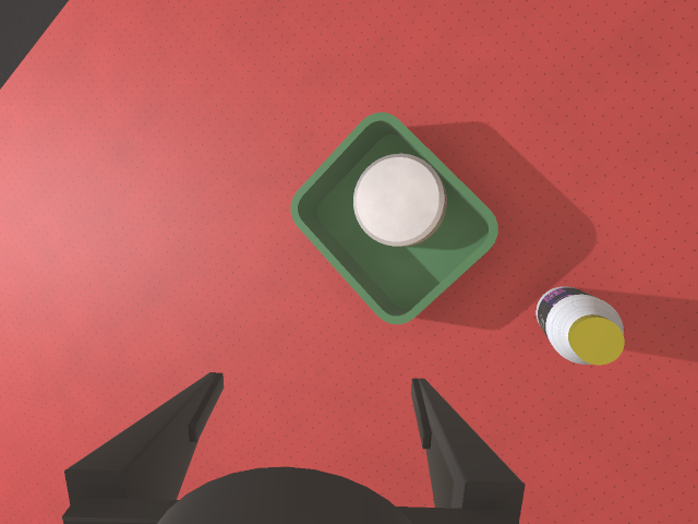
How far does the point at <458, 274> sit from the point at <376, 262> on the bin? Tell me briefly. Estimated: 3.9 inches.
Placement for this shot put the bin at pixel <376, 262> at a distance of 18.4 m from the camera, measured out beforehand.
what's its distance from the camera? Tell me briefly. Roughly 18.4 inches. The 18.4 m figure must have the wrong number or unit.
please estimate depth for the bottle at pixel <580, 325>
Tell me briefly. 11.6 inches or so.
